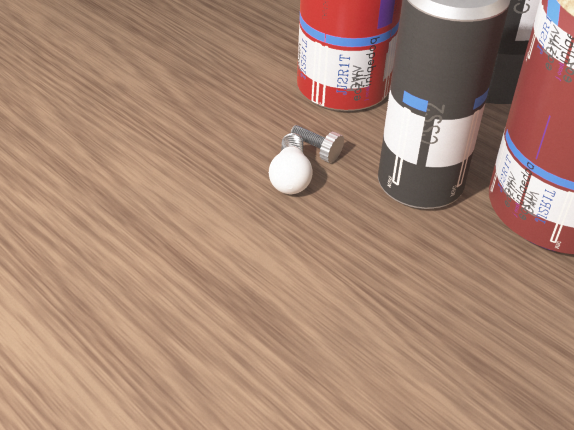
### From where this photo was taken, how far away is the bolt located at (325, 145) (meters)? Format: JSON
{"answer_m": 0.497}

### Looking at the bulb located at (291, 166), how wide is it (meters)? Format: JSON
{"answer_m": 0.024}

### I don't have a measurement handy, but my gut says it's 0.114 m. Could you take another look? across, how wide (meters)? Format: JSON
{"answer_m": 0.024}

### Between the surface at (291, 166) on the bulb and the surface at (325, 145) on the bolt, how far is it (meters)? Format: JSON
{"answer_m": 0.039}

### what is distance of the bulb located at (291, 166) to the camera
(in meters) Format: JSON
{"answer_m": 0.47}

